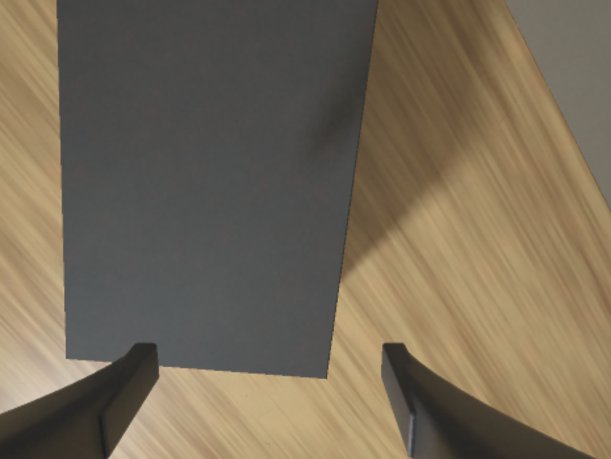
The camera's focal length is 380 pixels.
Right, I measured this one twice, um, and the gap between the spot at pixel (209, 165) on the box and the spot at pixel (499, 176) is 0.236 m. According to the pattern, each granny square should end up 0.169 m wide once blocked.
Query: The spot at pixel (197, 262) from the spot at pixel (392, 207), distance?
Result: It comes to 0.17 m.
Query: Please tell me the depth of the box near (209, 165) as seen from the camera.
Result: The depth is 0.196 m.
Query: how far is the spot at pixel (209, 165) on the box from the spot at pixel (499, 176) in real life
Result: I get 0.236 m.
